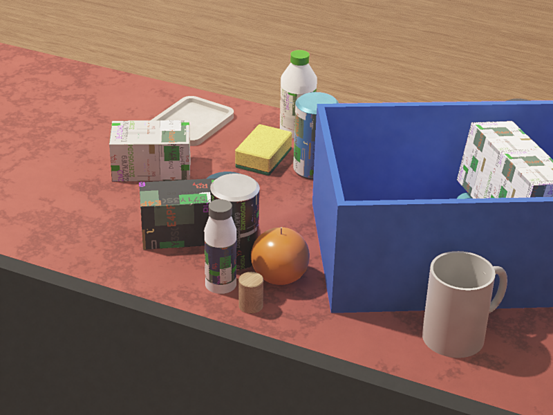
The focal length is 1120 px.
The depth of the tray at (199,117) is 1.89 m.
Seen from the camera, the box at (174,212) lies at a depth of 1.55 m.
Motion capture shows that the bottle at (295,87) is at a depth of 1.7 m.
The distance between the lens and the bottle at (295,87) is 1.7 m.
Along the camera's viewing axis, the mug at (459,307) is 1.29 m out.
